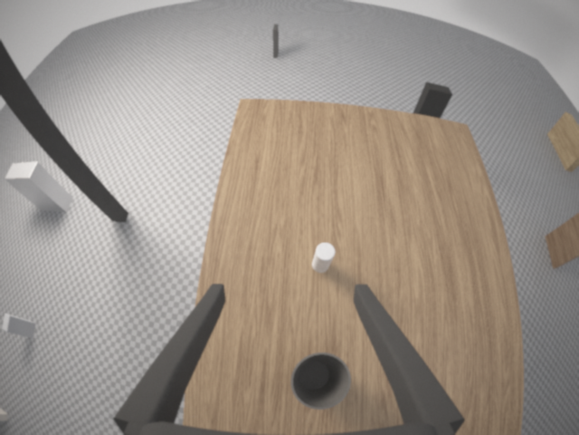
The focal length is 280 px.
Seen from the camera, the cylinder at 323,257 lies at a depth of 449 millimetres.
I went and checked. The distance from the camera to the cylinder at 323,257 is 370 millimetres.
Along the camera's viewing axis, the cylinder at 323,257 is 370 millimetres out.
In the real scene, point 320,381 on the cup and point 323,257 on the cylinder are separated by 178 millimetres, point to point.
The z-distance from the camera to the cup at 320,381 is 344 millimetres.
